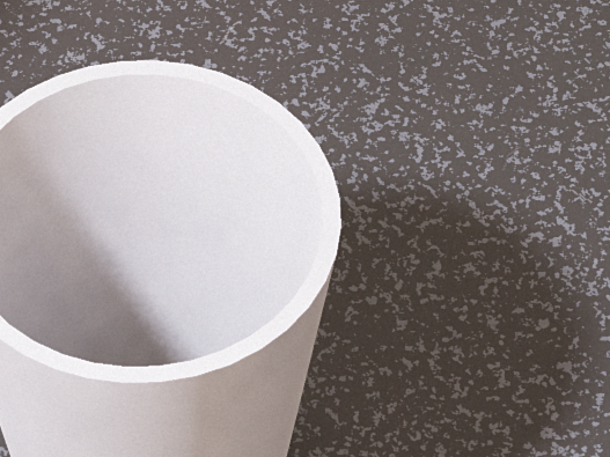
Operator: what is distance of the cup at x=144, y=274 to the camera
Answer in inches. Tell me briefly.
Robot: The camera is 23.5 in from the cup at x=144, y=274.
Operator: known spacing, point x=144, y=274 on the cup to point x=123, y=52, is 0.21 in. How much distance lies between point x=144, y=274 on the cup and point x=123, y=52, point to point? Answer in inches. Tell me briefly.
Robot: 0.21 in can't be right. It looks like about 3.4 in.
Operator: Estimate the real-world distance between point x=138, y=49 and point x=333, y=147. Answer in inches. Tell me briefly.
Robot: ~1.9 in
